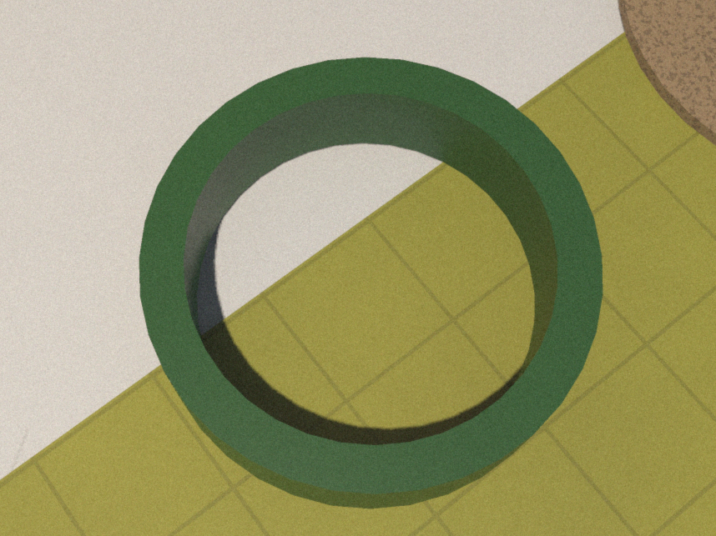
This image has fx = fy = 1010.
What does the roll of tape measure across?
0.094 metres.
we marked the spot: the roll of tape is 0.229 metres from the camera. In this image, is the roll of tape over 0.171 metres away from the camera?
Yes.
